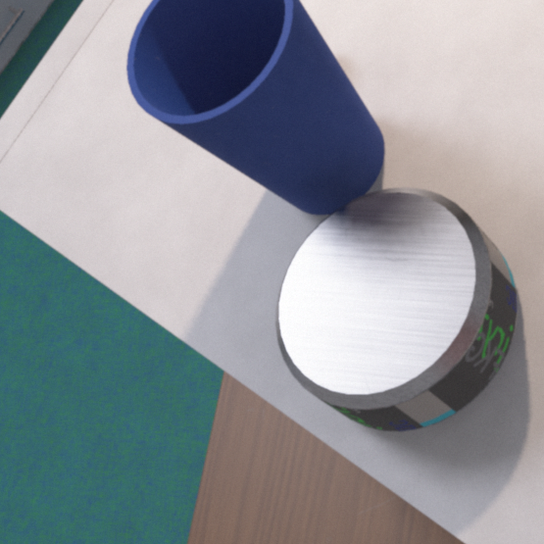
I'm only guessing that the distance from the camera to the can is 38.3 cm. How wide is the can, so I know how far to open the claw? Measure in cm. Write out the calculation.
Distance: about 44.9 cm
Edge pixels: (313, 394), (480, 228)
Span in the image = sqrt((480 - 313)^2 + (394 - 228)^2) = 235 px
Focal length: about 1280 px
Actual span = distance * span in the image / focal length = 44.9 * 235 / 1280 = 8.2 cm
